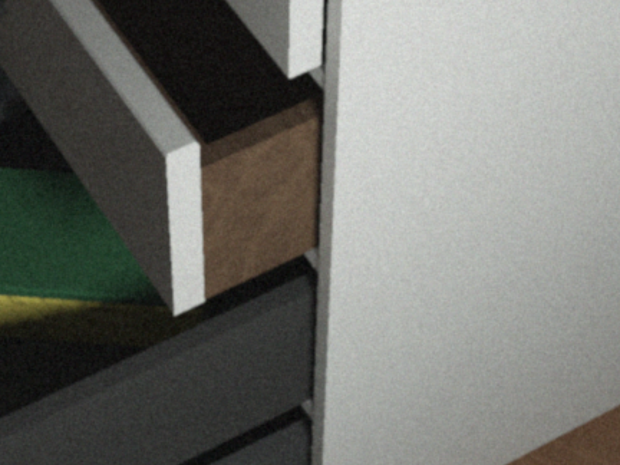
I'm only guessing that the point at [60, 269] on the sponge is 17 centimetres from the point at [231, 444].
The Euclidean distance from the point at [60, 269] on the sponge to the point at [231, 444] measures 15 centimetres.
